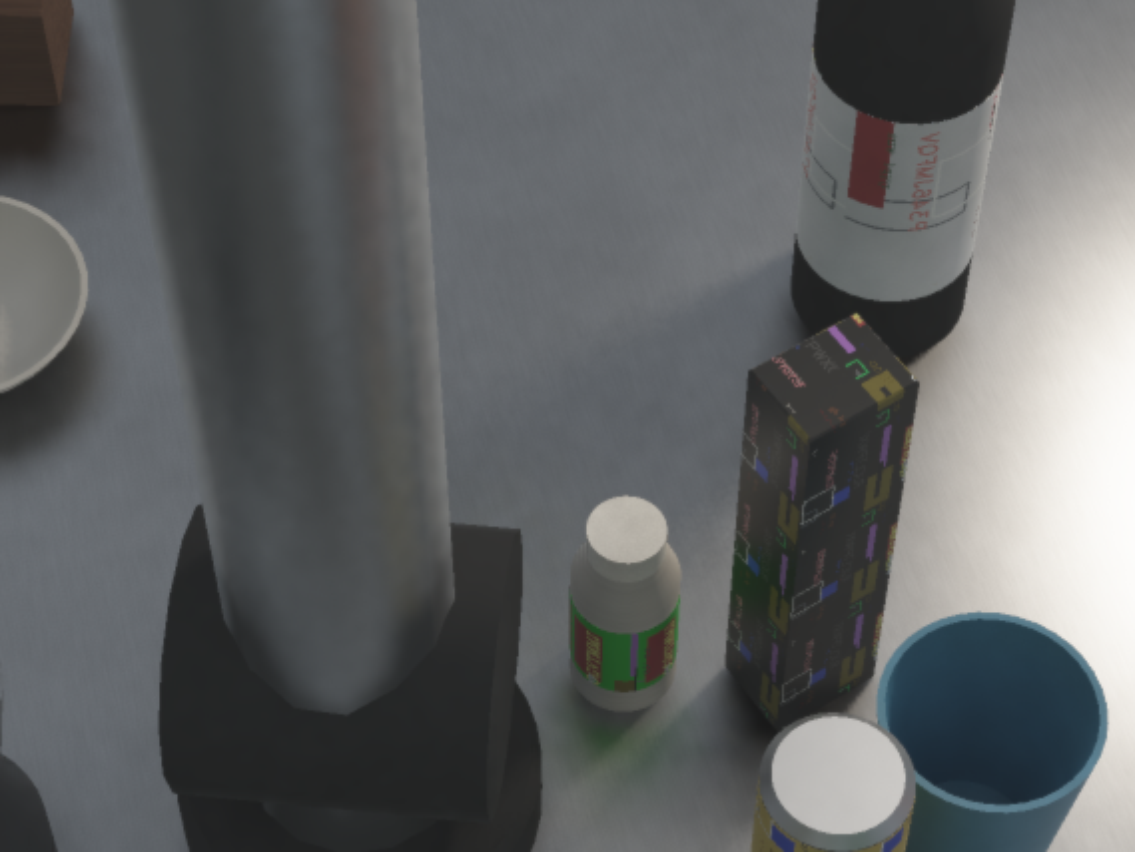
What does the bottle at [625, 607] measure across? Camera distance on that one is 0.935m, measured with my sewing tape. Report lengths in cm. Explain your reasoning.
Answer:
Distance = 93.5 cm, as given
Opposite edges: (571, 604), (679, 604)
Apparent span = 679 − 571 = 108 px
Focal length ≈ 2980 px
True span = distance × apparent span ÷ focal length = 93.5 × 108 ÷ 2980 = 3.4 cm
